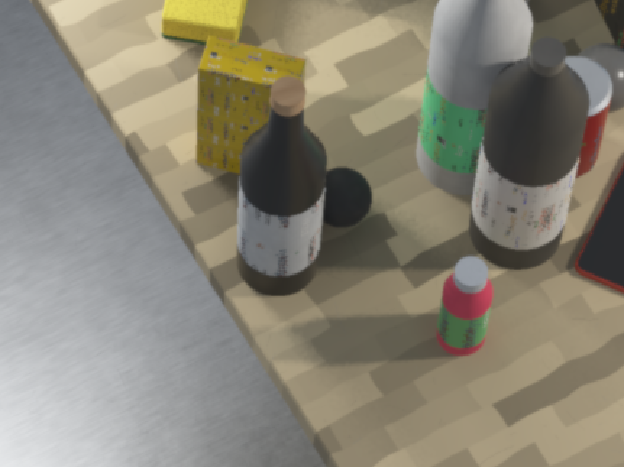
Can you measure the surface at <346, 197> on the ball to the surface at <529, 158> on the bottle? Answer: 22 cm
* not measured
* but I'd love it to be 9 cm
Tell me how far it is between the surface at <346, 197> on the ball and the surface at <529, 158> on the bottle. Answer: 22 cm
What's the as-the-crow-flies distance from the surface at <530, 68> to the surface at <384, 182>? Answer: 32 cm
